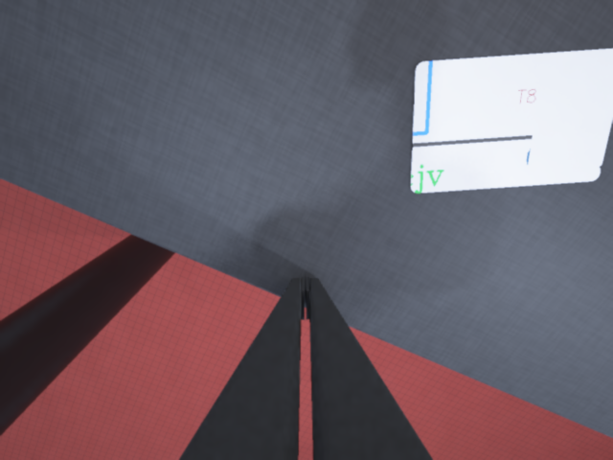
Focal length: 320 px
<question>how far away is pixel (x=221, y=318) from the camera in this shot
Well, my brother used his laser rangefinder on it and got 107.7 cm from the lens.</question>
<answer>107.7 cm.</answer>
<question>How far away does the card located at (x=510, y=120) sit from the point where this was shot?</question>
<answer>15.7 cm.</answer>
